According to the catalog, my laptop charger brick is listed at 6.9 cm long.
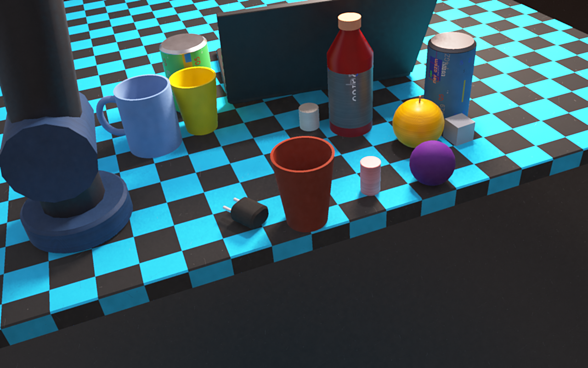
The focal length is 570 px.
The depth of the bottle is 77.3 cm.
